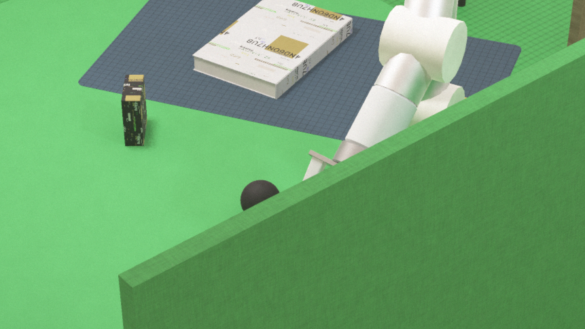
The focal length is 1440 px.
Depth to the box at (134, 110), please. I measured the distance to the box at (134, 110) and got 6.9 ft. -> 6.9 ft
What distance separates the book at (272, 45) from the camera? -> about 7.6 ft
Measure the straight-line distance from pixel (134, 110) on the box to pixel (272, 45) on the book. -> about 1 ft
